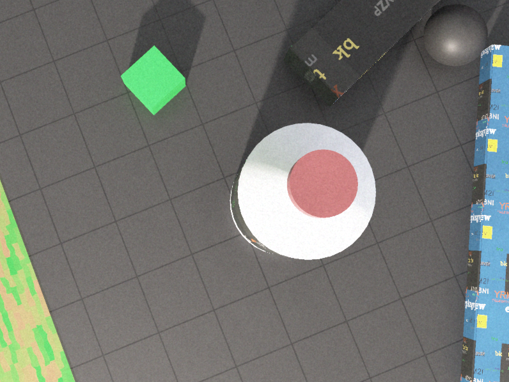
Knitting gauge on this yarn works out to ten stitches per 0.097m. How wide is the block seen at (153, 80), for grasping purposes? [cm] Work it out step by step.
Depth ≈ 55.0 cm
Opposite edges: (136, 96), (171, 64)
Apparent size = sqrt((171 - 136)^2 + (96 - 64)^2) = 47 px
Focal length ≈ 870 px
Actual size = depth * apparent size / focal length = 55.0 * 47 / 870 = 3.0 cm
